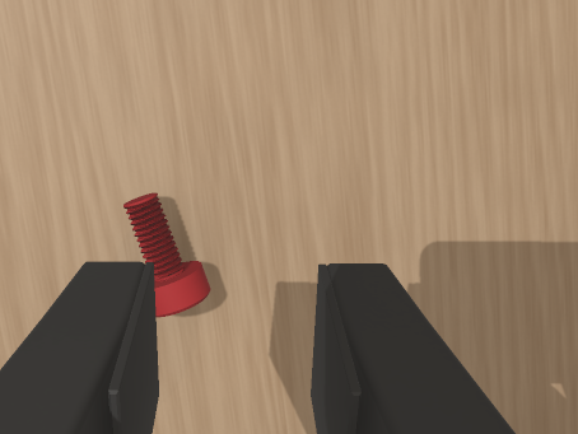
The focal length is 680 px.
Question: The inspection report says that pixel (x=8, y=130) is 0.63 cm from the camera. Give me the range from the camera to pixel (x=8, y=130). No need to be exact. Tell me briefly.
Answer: Roughly 18 cm. The 0.63 cm figure must have the wrong number or unit.

